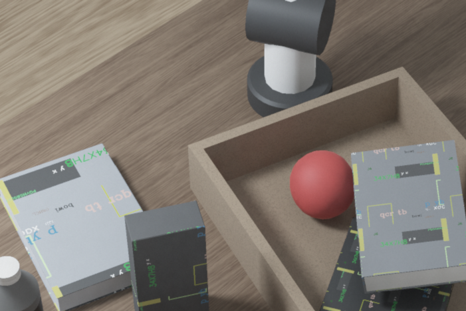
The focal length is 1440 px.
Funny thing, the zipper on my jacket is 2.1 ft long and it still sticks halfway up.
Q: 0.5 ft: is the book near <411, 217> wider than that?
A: no
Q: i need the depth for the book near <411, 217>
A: 5.3 ft
